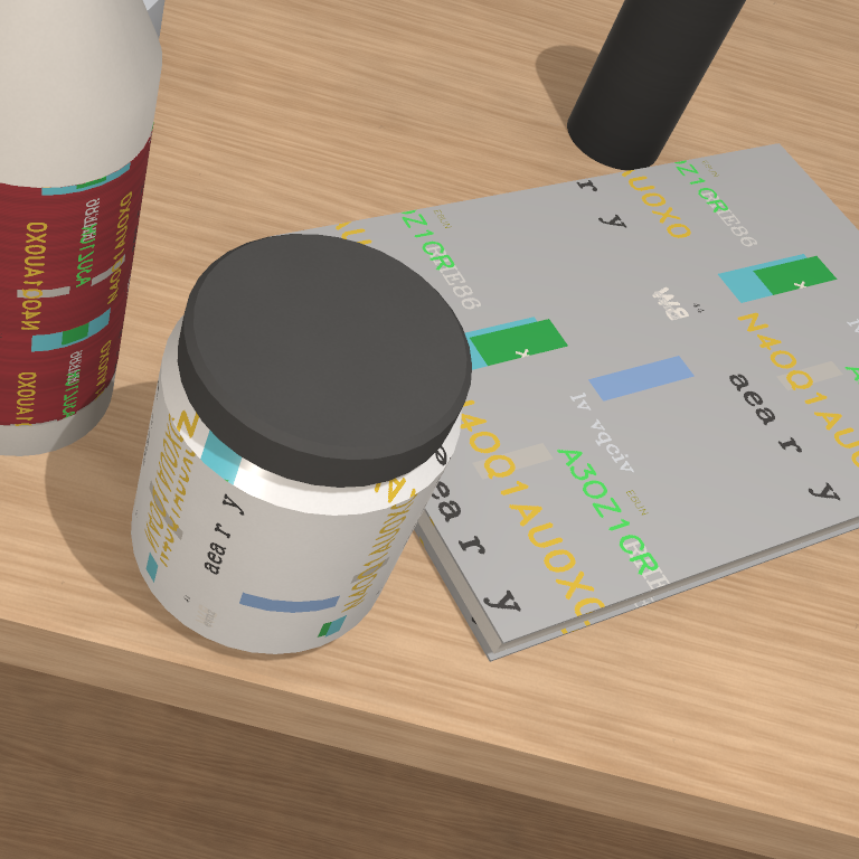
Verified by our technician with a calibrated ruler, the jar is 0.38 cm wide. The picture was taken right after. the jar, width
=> Roughly 7.2 cm. The 0.38 cm figure must have the wrong number or unit.
